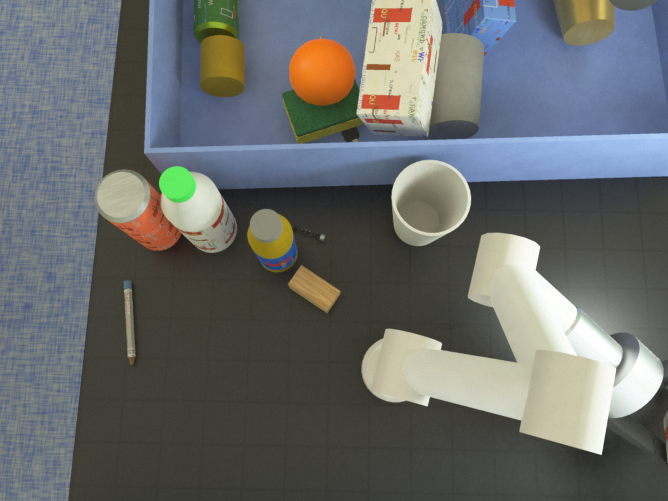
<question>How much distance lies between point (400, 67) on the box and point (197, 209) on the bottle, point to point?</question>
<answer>~24 cm</answer>
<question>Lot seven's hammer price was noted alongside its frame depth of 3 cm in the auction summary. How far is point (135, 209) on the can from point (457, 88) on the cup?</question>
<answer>~36 cm</answer>
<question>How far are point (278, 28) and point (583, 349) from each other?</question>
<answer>~52 cm</answer>
